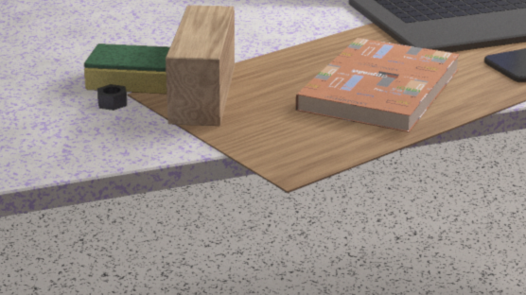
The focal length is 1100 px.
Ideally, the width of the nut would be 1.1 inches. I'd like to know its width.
1.2 inches.
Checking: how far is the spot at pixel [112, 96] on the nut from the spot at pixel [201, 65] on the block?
4.9 inches.
